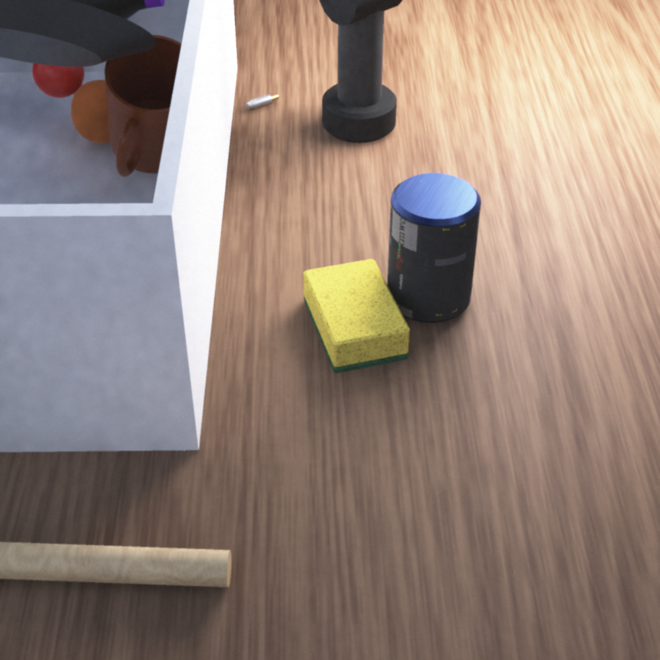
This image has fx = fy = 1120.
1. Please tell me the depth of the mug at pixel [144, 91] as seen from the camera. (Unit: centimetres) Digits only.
113.5
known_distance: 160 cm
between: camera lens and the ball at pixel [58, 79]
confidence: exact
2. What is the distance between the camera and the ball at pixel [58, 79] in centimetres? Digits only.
160
